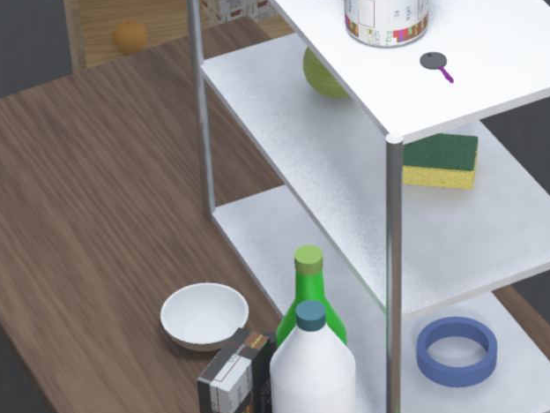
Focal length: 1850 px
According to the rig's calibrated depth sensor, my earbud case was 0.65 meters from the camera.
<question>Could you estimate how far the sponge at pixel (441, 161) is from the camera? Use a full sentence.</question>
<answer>Measured from the camera, the sponge at pixel (441, 161) is 2.06 meters away.</answer>
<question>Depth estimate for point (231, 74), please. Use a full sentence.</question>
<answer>Along the camera's viewing axis, point (231, 74) is 2.26 meters out.</answer>
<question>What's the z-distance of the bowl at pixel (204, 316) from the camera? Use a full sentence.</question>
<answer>The scene depth at the bowl at pixel (204, 316) is 2.29 meters.</answer>
